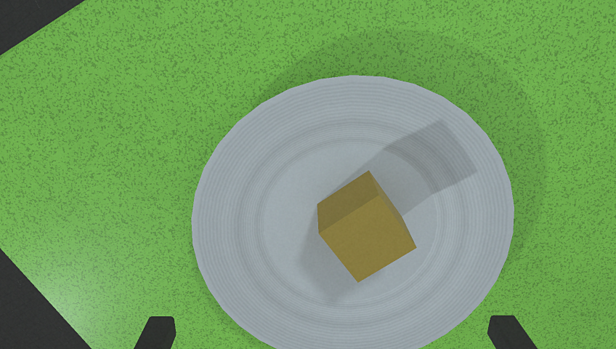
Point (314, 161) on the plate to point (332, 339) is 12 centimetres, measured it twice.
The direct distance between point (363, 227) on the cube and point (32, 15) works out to 115 centimetres.
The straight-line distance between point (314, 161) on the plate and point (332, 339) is 12 centimetres.
